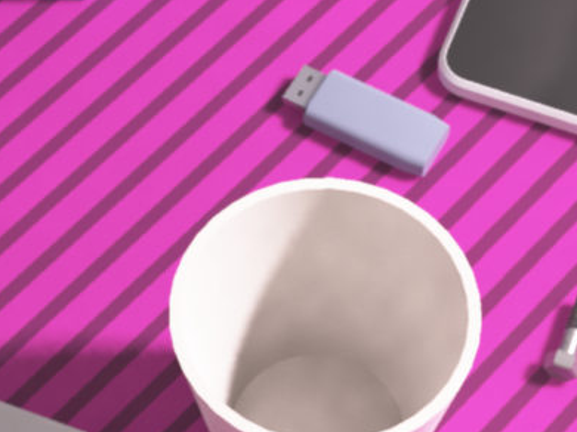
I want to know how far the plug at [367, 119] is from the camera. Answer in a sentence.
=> The distance between the lens and the plug at [367, 119] is 65 centimeters.
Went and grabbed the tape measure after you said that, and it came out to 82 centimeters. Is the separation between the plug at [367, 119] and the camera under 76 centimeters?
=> No.
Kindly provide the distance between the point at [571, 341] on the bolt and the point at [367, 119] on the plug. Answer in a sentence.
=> The direct distance between the point at [571, 341] on the bolt and the point at [367, 119] on the plug works out to 12 centimeters.
